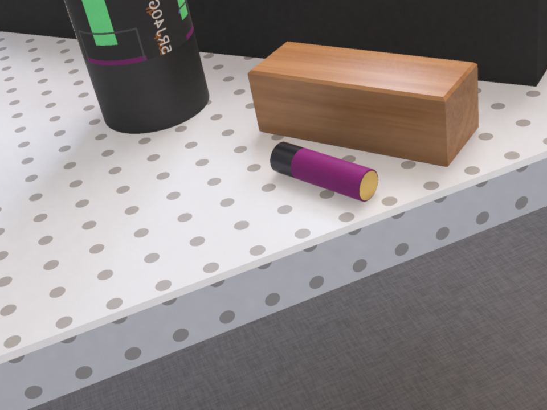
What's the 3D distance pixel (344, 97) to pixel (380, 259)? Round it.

Roughly 7 centimetres.

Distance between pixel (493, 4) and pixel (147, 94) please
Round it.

Roughly 18 centimetres in a straight line.

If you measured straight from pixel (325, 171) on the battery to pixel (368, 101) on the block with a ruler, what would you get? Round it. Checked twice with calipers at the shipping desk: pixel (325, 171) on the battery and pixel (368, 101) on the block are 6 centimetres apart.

I get 6 centimetres.

